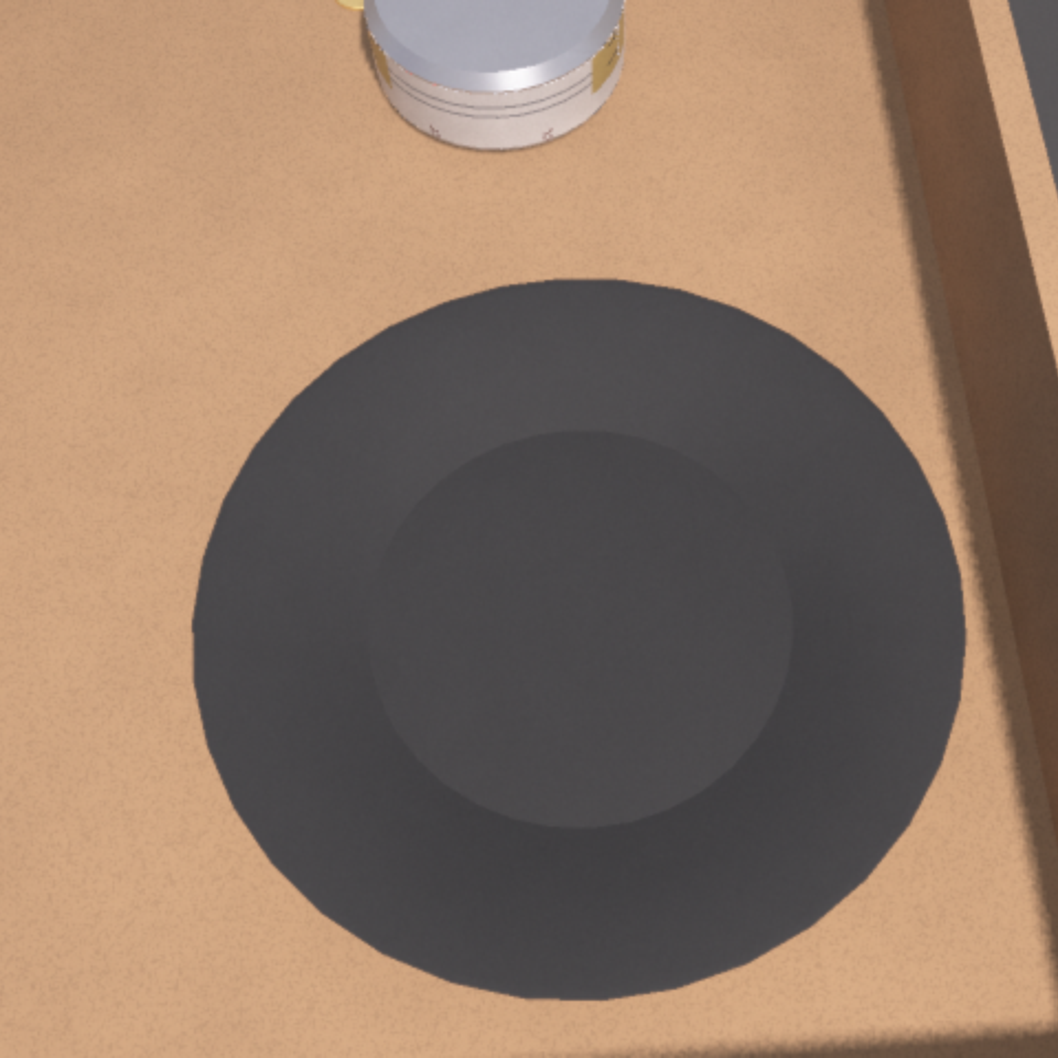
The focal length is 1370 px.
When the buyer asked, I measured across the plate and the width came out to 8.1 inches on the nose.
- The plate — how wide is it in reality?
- 8.1 inches
